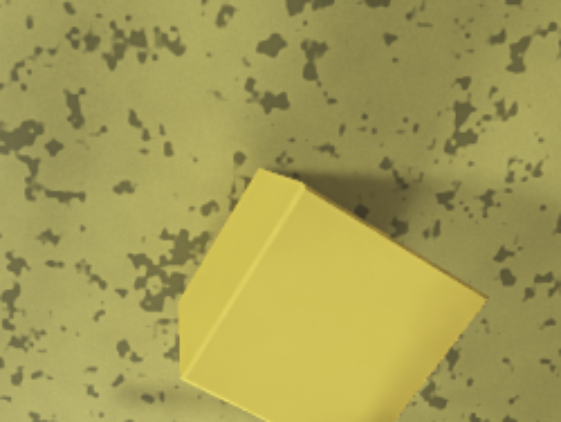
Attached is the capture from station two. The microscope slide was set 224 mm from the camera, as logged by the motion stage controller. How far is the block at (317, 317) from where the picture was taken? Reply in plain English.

The distance between the lens and the block at (317, 317) is 91 mm.

